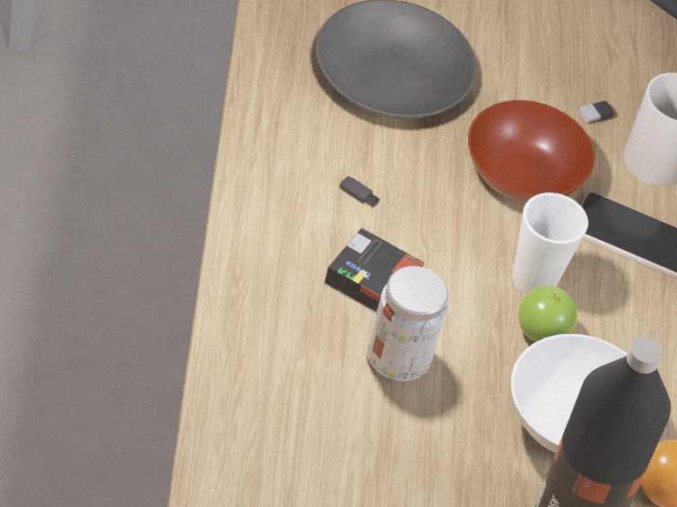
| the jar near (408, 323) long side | 0.13 m |
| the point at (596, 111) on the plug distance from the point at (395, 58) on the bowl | 0.24 m |
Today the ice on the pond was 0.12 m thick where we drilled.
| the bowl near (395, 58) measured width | 0.19 m |
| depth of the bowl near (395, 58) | 2.84 m |
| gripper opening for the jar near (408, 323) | 0.07 m |
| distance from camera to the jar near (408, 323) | 2.47 m |
